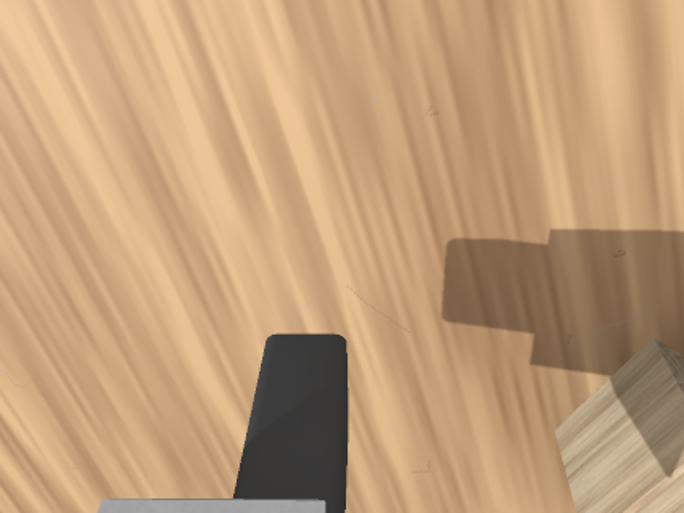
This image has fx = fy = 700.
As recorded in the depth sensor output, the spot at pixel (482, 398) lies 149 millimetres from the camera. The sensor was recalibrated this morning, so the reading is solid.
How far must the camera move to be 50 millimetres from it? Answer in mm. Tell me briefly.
That would be 99 millimetres.

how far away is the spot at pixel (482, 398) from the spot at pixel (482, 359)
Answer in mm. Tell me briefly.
Straight line: 10 millimetres.

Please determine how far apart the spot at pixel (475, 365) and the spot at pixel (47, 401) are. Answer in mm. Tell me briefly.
Straight line: 95 millimetres.

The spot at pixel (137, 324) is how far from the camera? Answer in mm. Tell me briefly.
Depth: 146 millimetres.

